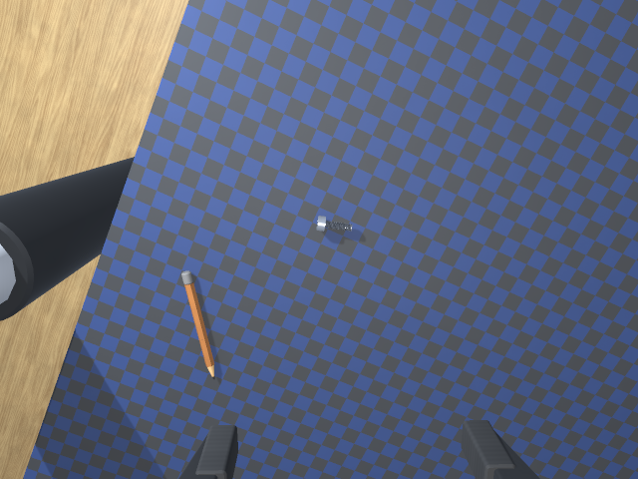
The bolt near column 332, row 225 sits 357 millimetres from the camera.
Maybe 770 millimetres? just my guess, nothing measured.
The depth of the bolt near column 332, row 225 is 357 millimetres.
